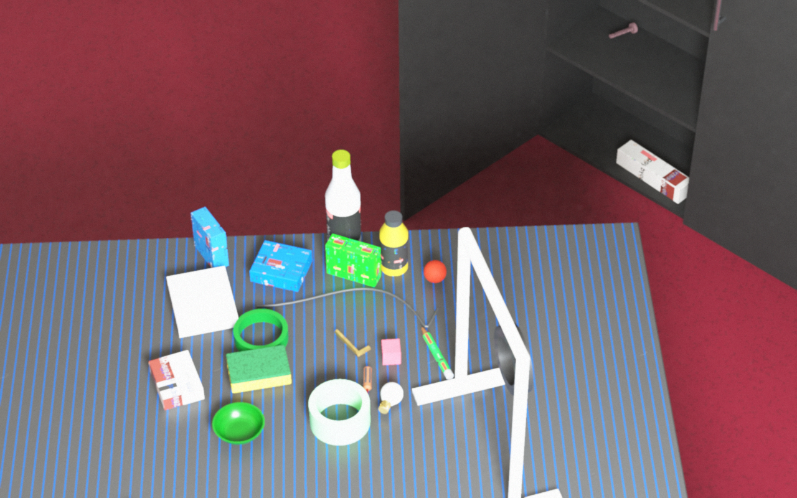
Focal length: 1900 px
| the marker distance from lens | 3.23 m |
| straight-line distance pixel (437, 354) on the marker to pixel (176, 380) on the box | 0.44 m |
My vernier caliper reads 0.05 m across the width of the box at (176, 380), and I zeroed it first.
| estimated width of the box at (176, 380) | 0.05 m |
